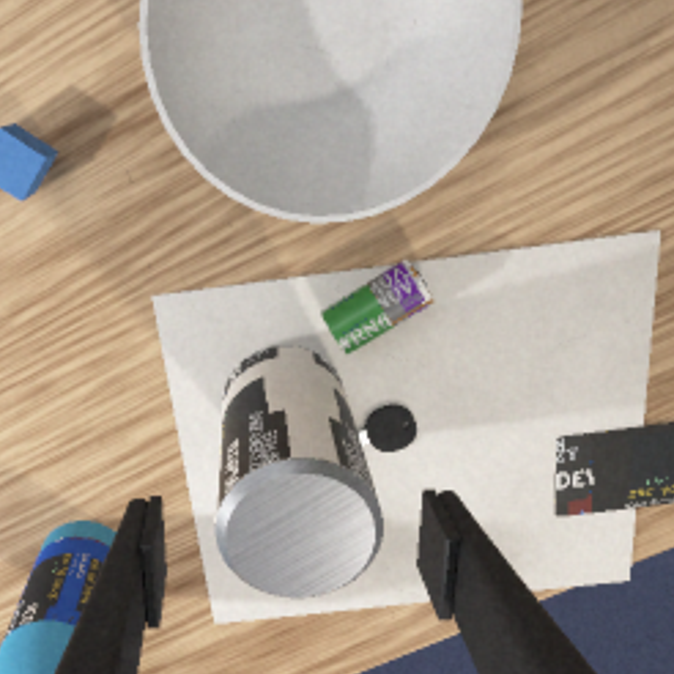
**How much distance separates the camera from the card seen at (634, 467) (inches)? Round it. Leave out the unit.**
17

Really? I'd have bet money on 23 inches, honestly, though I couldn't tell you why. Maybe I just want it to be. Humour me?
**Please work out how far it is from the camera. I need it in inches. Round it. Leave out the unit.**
17

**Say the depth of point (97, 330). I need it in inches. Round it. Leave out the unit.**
14

